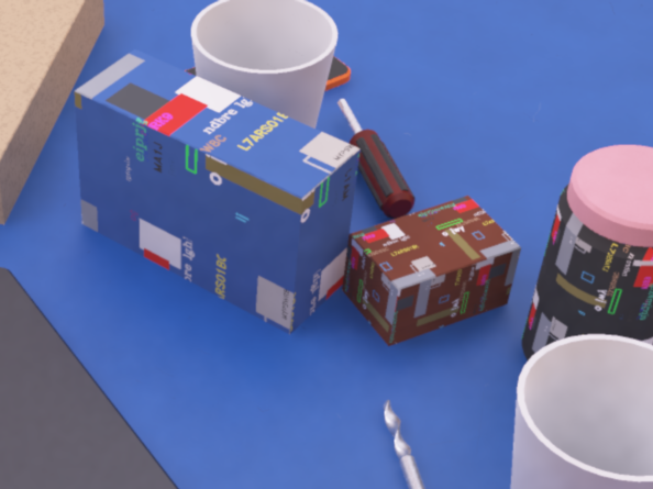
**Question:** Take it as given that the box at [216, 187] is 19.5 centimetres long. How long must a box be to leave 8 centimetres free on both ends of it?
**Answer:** 35.5 centimetres.

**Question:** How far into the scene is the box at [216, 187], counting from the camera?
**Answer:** 83.7 centimetres.

